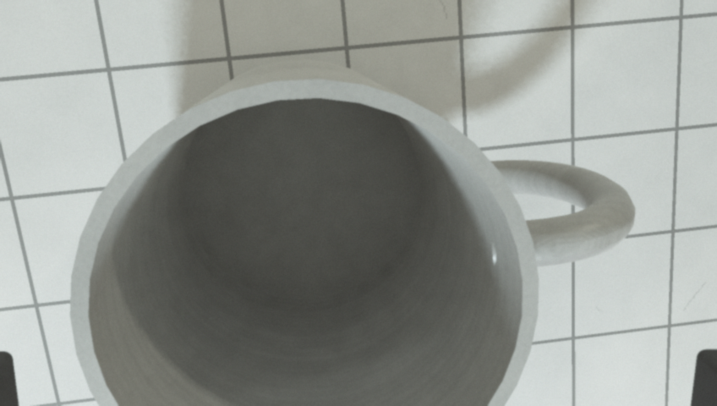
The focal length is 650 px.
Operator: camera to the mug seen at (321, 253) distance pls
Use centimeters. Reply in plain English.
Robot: It's roughly 21.4cm from the lens.
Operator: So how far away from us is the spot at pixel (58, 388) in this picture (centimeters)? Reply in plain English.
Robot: Looks like 22.1cm.
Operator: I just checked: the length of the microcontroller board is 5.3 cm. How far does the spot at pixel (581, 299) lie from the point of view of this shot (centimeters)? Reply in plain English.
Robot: Around 23.3cm.
